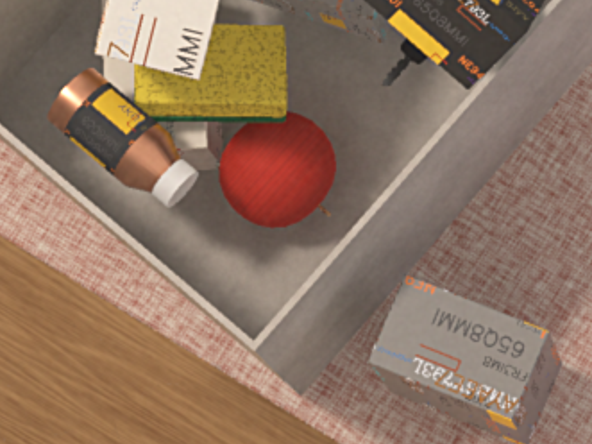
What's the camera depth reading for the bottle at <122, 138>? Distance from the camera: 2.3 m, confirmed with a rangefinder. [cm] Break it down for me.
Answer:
Distance from the camera = 230.0 cm (as stated)
Answer: 230.0 cm
